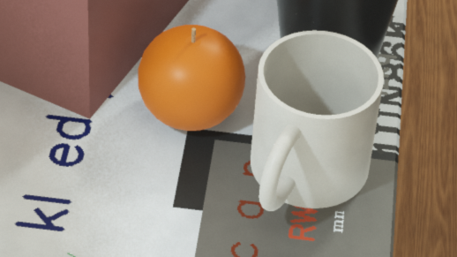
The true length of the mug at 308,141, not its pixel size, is 0.107 m.
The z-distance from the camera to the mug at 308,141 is 0.899 m.
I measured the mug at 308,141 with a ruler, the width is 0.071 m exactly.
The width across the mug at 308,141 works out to 0.071 m.
